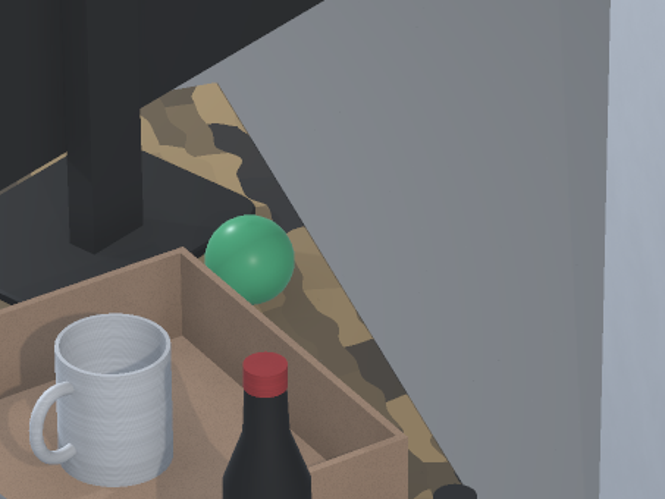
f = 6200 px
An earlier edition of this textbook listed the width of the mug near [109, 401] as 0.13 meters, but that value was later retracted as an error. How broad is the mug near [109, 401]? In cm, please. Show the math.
Depth ≈ 438.3 cm
Endpoints: (38, 400), (171, 400)
Size in the image = 171 − 38 = 133 px
Physical size = depth × size in the image ÷ focal length = 438.3 × 133 ÷ 6200 = 9.4 cm
